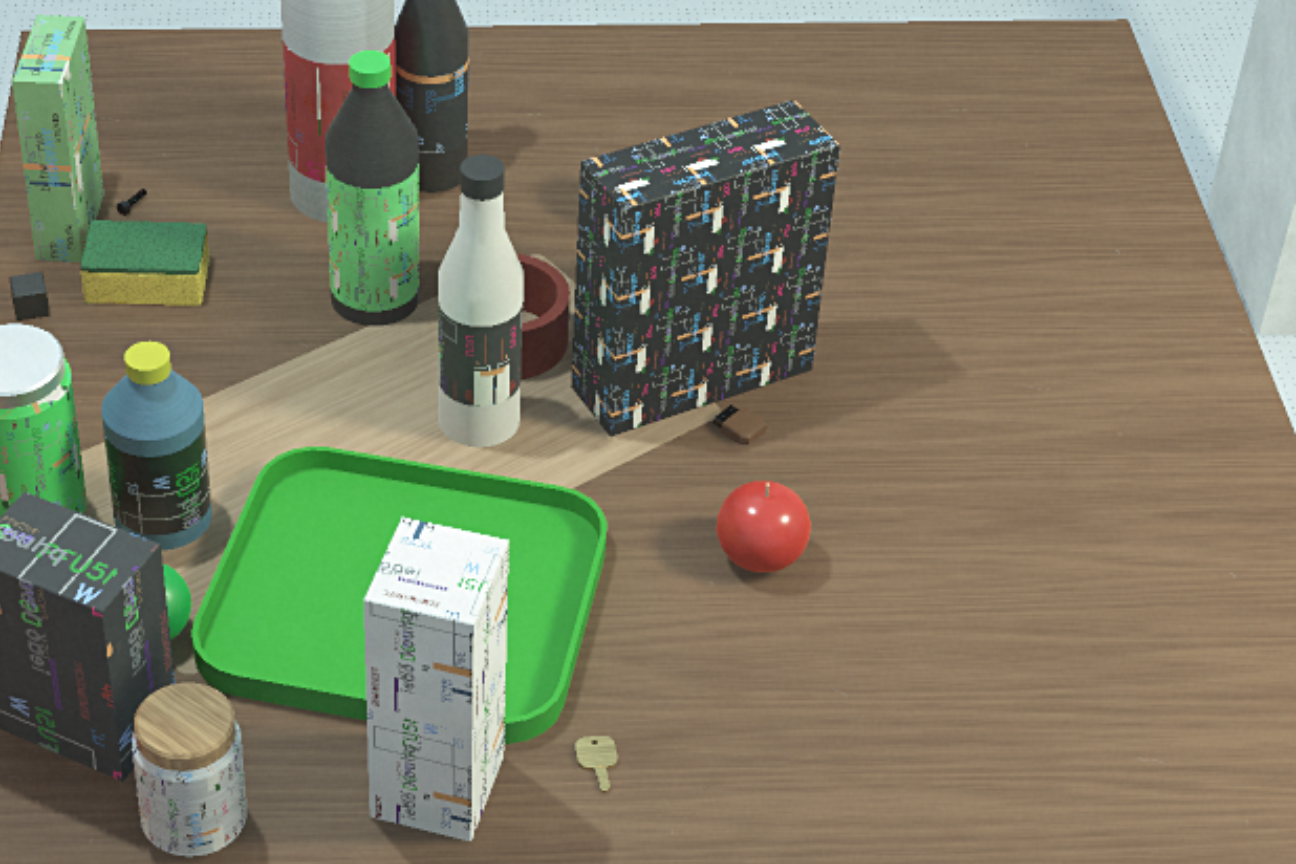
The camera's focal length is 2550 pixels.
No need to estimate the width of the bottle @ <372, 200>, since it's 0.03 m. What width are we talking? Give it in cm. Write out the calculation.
Actual size ≈ 3.0 cm, as given
There's nothing to calculate: the width is 3.0 cm.
